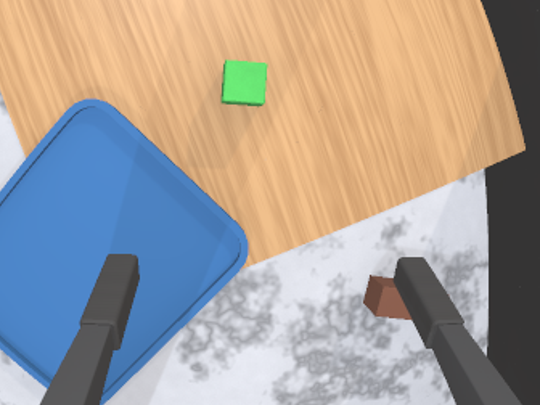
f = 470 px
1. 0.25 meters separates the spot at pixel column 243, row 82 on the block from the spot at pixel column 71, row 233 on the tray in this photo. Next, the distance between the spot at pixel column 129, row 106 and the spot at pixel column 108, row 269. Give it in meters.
0.393 meters
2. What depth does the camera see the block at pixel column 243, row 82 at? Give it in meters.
0.463 meters
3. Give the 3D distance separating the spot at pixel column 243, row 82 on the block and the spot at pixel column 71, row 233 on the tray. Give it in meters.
0.25 meters
